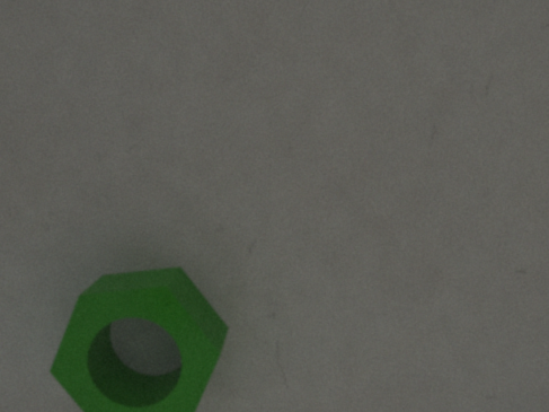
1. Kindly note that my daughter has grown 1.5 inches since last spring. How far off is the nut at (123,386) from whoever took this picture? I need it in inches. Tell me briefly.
The camera is separated from the nut at (123,386) by 5.7 inches.
